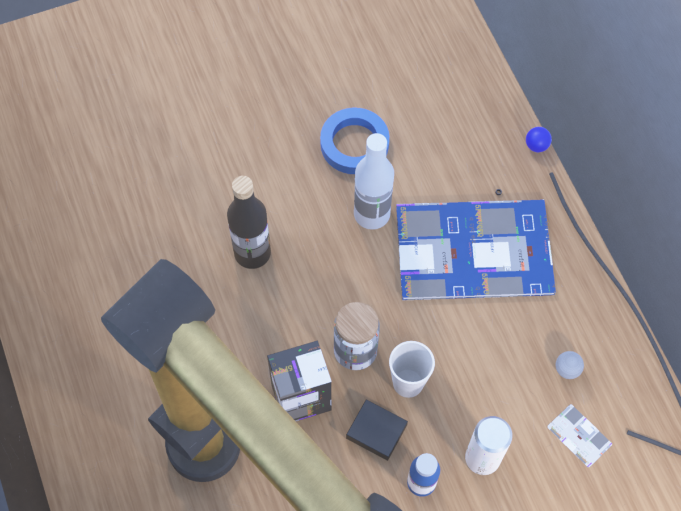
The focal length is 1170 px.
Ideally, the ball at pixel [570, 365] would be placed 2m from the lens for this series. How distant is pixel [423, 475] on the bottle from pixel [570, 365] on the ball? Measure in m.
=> It's about 0.3m.
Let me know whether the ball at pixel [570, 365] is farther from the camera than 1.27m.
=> yes
